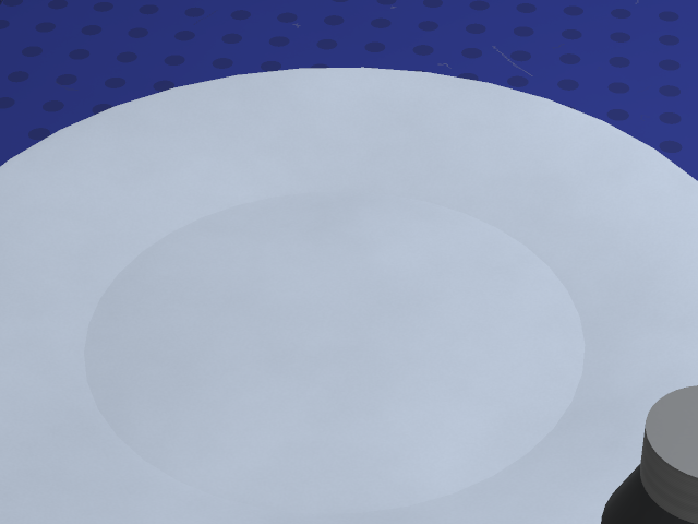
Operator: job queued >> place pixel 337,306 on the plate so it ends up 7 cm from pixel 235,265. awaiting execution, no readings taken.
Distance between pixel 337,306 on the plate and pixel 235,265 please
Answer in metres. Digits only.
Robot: 0.04
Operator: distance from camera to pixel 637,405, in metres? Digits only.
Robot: 0.511
